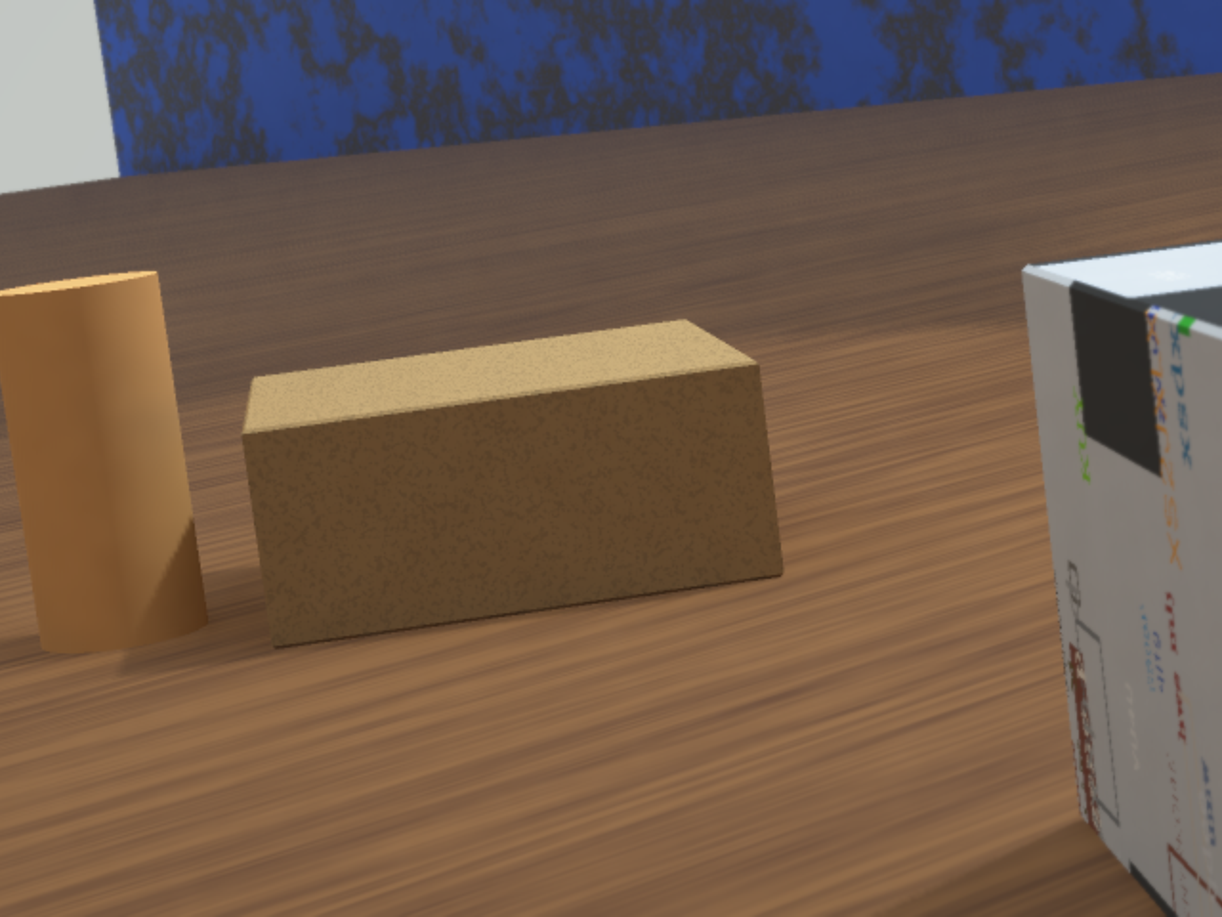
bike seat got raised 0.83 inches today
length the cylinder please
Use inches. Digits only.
3.1
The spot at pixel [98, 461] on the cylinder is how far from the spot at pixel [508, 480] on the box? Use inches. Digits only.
3.5
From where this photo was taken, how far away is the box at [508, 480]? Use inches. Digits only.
24.1
